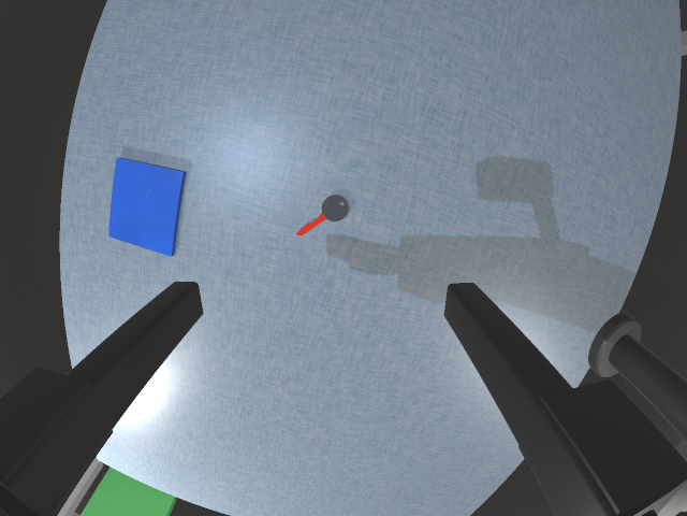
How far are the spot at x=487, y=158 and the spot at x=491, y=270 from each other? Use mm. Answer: ~106 mm
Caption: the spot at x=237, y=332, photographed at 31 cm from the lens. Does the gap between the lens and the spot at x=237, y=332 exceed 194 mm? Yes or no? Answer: yes
